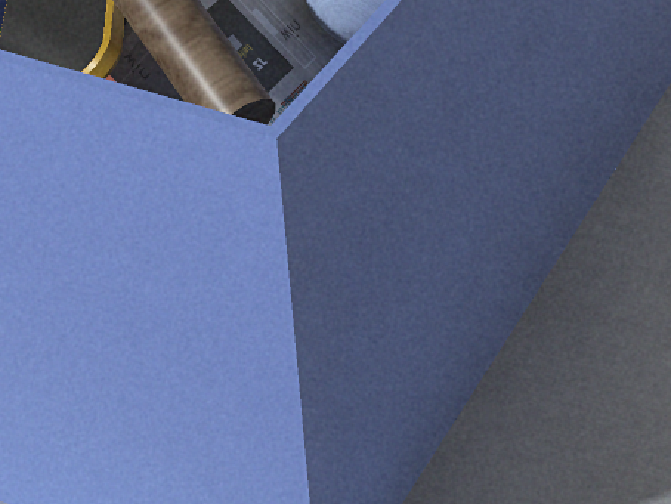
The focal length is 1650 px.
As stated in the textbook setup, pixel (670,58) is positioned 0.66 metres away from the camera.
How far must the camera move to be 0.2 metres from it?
0.46 metres.

